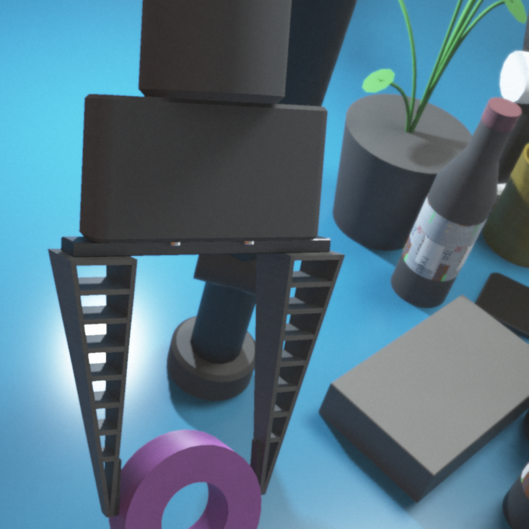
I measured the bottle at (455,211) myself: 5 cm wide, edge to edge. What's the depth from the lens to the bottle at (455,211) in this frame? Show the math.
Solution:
Physical size = 5.0 cm (as stated)
Opposite edges: (431, 187), (487, 215)
Apparent size = sqrt((487 - 431)^2 + (215 - 187)^2) = 63 px
Focal length: about 930 px
Depth = focal length * physical size / apparent size = 930 * 5.0 / 63 = 73.8 cm
